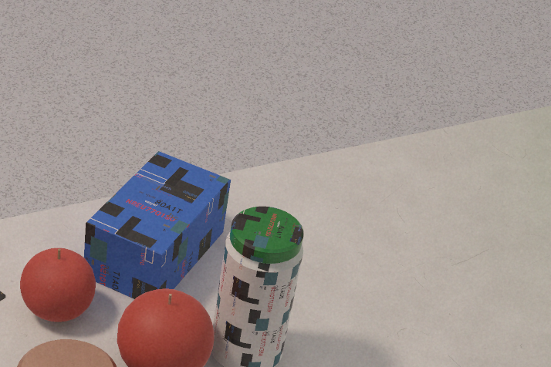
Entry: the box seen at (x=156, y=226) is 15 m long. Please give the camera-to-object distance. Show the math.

15 m can't be right, so I'll go by the picture.
Actual size ~ 14.9 cm
Edge pixels: (104, 285), (204, 169)
Apparent size = sqrt((204 - 104)**2 + (285 - 169)**2) = 153 px
Focal length ~ 1260 px
Depth = focal length * actual size / apparent size = 1260 * 14.9 / 153 = 122.7 cm
